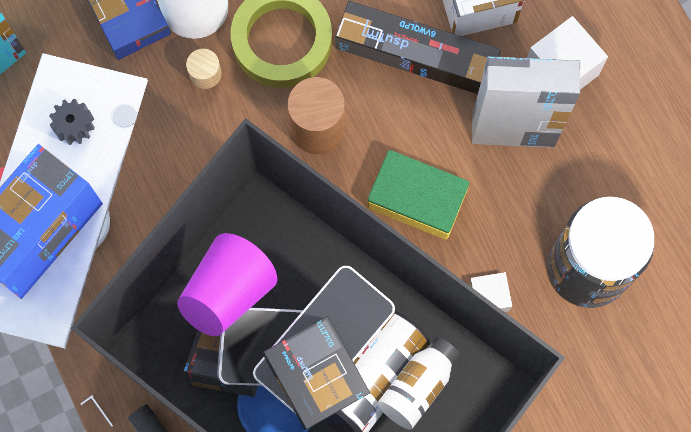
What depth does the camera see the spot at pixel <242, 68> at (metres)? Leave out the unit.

1.53

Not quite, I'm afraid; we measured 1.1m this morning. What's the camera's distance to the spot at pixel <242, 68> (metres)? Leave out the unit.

1.1

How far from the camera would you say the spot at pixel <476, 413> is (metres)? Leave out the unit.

1.04

